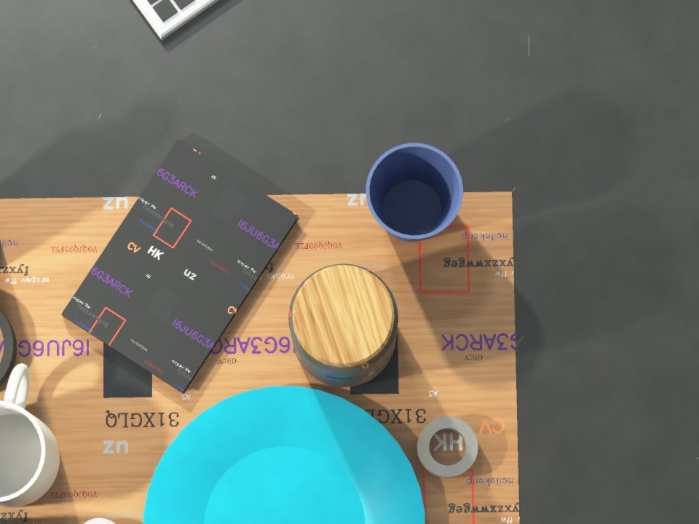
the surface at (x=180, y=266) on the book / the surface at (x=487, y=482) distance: 0.3 m
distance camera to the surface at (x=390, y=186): 2.2 m
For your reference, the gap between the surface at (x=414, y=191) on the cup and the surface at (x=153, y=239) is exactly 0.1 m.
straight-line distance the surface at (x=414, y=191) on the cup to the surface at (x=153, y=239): 0.1 m
